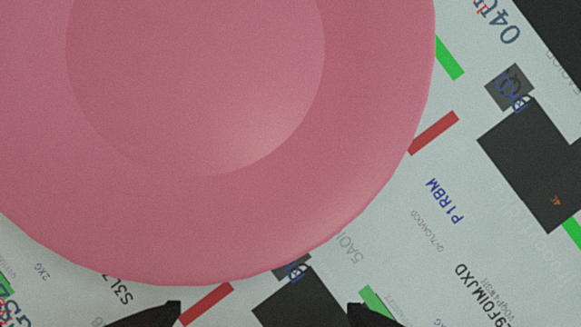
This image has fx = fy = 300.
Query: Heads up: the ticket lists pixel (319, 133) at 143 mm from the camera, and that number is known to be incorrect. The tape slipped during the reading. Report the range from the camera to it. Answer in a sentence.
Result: That's 163 mm.
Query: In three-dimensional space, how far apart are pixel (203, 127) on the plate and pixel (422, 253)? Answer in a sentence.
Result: I get 141 mm.
